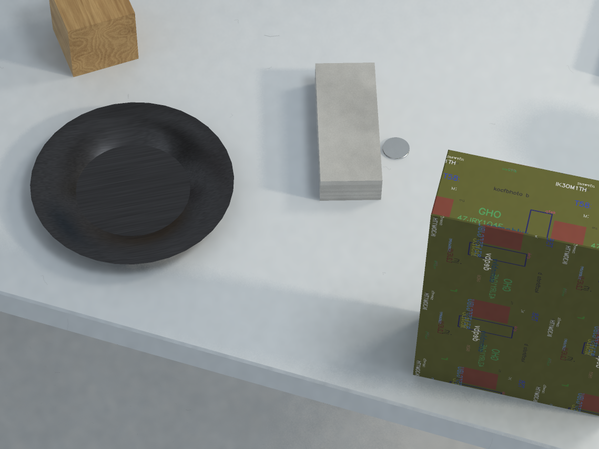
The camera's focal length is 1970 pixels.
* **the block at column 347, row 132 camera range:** 1.6 metres
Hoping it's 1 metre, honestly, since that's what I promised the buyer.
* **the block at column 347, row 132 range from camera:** 1.6 metres
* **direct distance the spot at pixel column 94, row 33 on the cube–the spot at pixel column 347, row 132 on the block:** 0.2 metres
